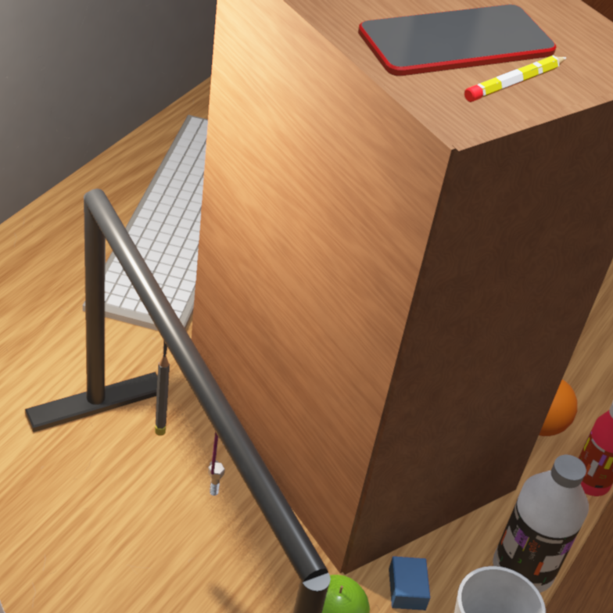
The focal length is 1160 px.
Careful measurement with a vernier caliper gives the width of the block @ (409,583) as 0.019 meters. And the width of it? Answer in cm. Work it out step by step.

Actual span = 1.9 cm (from the question)
Answer: 1.9 cm
